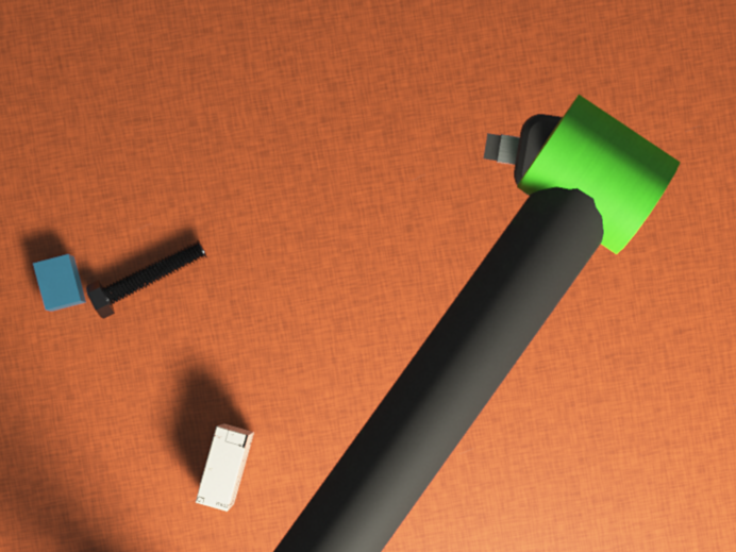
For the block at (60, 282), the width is 0.04 metres.
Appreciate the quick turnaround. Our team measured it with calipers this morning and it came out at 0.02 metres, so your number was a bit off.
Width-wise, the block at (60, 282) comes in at 0.02 metres.
